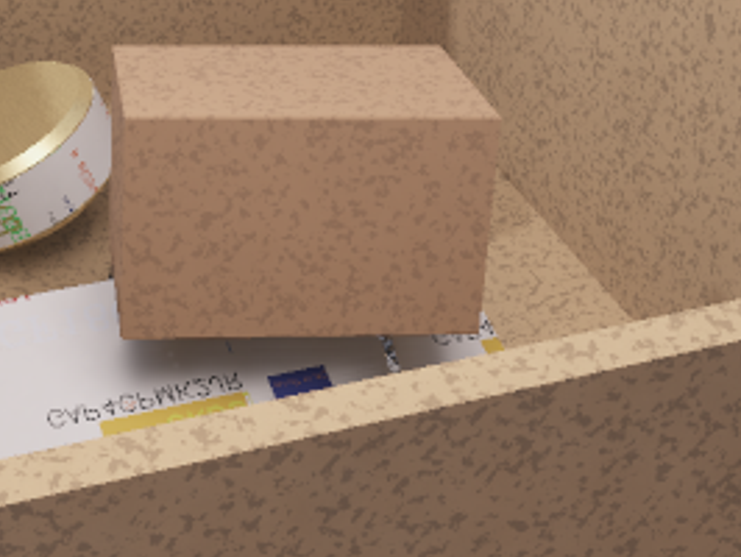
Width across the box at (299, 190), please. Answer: approximately 4.3 inches
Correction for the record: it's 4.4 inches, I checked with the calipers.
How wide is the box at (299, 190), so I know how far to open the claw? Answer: 4.4 inches
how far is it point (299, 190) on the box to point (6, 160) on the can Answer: approximately 6.5 inches
